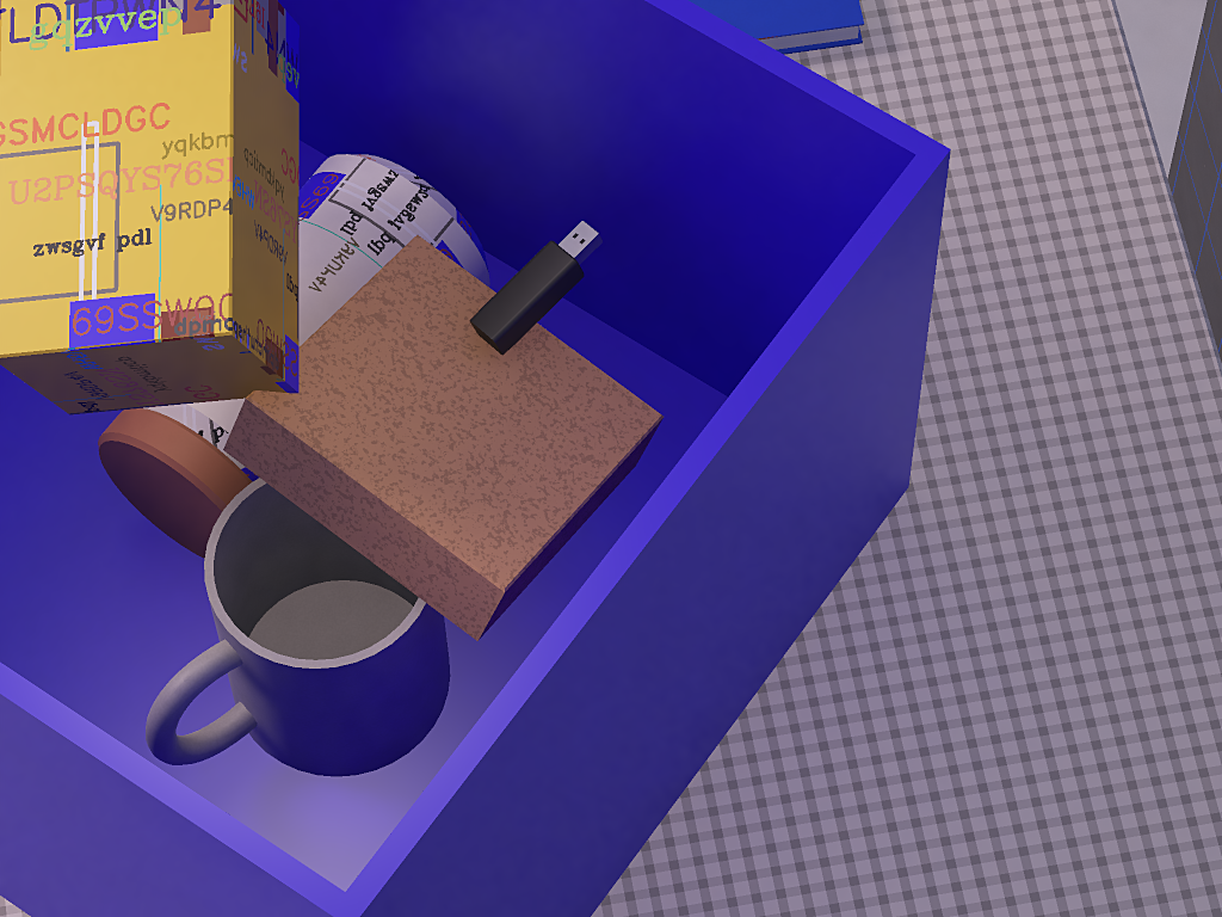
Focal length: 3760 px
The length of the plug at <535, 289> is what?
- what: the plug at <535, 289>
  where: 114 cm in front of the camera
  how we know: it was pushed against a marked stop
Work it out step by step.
Distance from the camera = 114.0 cm (given)
Endpoints: (484, 340), (595, 230)
Size in the image = √((595 − 484)² + (340 − 230)²) = 156 px
Actual size = distance from the camera × size in the image / focal length = 114.0 × 156 / 3760 = 4.7 cm
